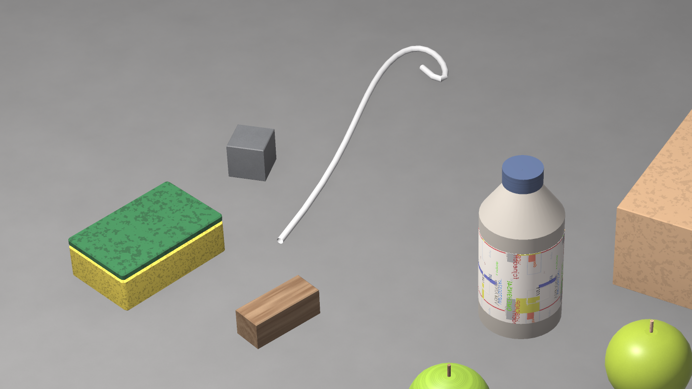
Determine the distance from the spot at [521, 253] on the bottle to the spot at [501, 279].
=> 0.03 m
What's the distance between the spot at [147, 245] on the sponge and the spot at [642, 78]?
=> 0.49 m
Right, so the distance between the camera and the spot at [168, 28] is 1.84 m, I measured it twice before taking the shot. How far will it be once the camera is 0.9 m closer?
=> 0.94 m
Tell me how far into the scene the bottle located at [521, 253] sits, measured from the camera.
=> 1.46 m
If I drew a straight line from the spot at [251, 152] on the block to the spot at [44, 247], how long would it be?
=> 0.17 m
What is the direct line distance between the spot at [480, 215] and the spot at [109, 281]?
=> 0.27 m
